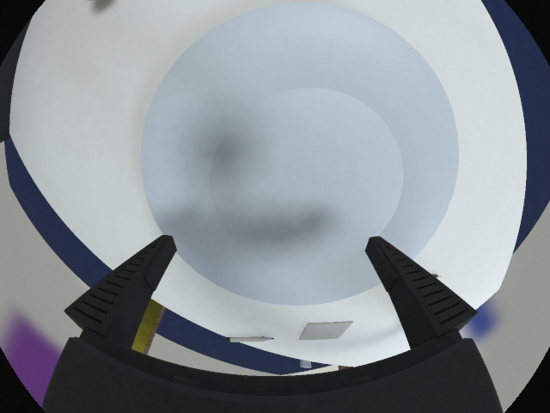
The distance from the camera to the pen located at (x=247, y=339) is 28.9 cm.
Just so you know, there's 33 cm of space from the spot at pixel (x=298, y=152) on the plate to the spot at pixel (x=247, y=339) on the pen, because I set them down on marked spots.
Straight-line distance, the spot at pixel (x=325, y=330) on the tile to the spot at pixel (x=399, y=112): 32.1 cm.
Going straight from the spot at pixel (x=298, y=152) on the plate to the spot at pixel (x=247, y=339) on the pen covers 33 cm.
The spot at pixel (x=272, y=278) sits 18.4 cm from the camera.
